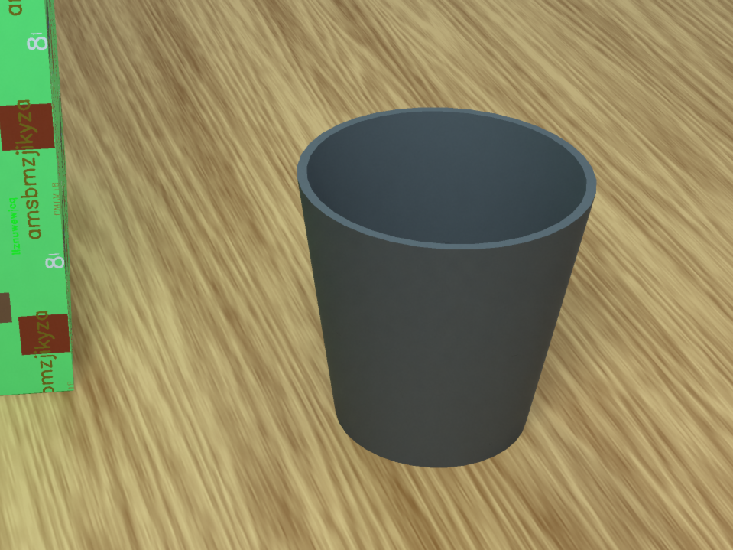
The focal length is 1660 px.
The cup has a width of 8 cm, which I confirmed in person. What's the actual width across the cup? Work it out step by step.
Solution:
Real size = 8.0 cm, as given
No estimate is needed, so the answer is 8.0 cm.
